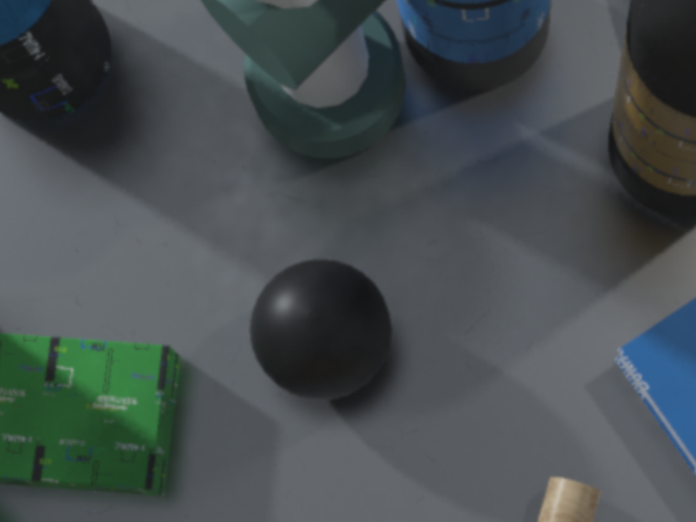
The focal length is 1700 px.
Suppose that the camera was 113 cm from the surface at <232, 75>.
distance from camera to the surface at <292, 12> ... 92.8 cm
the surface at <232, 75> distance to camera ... 113 cm
